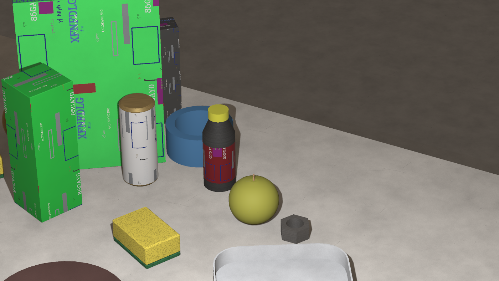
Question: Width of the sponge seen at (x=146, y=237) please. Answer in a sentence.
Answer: Measured across, the sponge seen at (x=146, y=237) comes to 0.06 meters.

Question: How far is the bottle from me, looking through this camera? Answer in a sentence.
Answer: The range from the camera to the bottle is 2.12 meters.

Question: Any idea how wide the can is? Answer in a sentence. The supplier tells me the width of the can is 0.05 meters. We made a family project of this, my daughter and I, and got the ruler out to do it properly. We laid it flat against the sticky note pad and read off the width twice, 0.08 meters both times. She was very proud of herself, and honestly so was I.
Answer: The can measures 0.05 meters across.

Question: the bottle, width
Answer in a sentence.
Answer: In reality, the bottle is 0.05 meters wide.

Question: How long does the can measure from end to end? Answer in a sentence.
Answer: The span of the can along its longest direction is 0.13 meters.

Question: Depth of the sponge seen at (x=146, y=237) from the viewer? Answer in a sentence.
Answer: The distance between the lens and the sponge seen at (x=146, y=237) is 1.93 meters.

